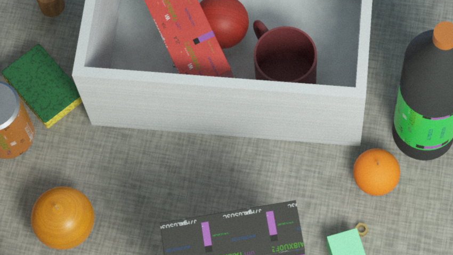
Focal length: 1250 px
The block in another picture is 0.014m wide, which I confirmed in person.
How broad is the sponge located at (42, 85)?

0.07m.

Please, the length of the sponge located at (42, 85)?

0.11m.

